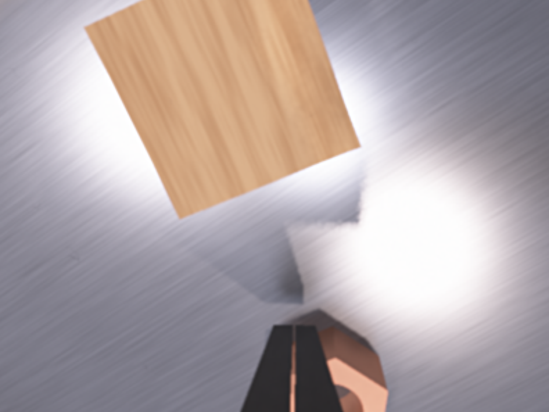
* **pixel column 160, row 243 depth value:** 13.3 centimetres.
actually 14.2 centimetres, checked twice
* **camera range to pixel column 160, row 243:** 14.2 centimetres.
